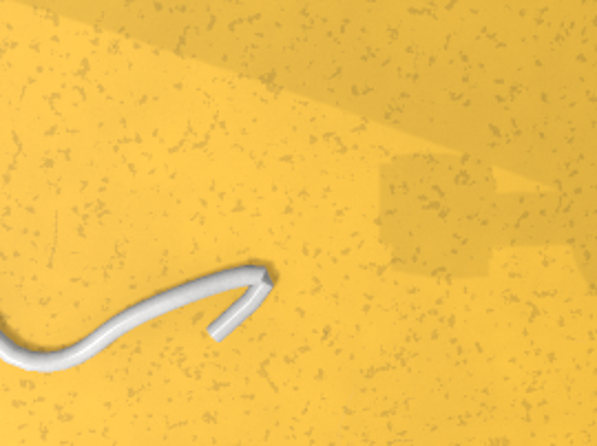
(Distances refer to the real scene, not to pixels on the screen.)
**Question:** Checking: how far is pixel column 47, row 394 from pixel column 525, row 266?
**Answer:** 165mm

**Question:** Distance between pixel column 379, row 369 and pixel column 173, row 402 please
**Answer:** 70mm

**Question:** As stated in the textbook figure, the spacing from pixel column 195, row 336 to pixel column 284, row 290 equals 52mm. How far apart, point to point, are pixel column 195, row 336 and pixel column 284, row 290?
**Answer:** 52mm

